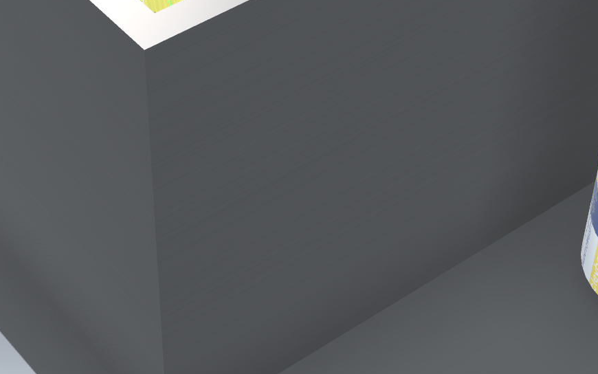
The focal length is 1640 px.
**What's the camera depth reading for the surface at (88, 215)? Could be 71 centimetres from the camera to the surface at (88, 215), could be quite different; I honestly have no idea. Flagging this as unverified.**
about 51.2 centimetres

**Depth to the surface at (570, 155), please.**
about 61.1 centimetres

